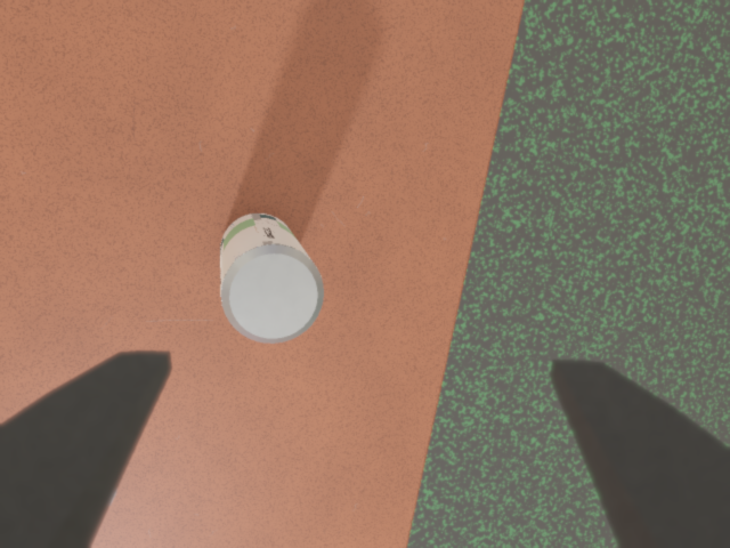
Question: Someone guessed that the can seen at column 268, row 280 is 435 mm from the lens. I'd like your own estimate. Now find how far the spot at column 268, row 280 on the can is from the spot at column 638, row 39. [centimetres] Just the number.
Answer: 113.2

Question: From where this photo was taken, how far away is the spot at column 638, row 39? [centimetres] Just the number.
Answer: 118.9

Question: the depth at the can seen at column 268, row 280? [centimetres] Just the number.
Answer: 31.8

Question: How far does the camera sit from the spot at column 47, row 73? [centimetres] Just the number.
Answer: 39.4

